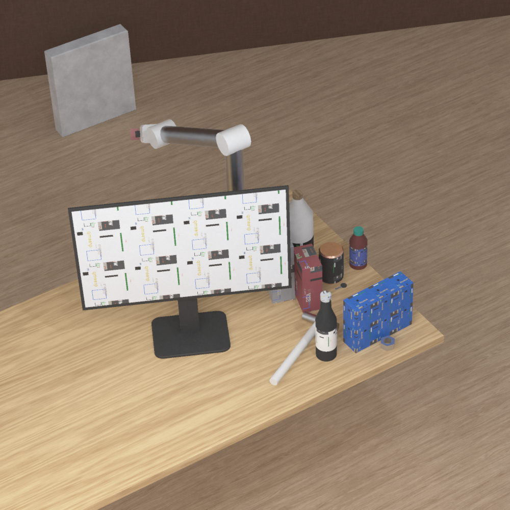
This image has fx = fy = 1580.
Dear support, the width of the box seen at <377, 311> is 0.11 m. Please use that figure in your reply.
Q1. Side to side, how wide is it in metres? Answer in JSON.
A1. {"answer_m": 0.11}

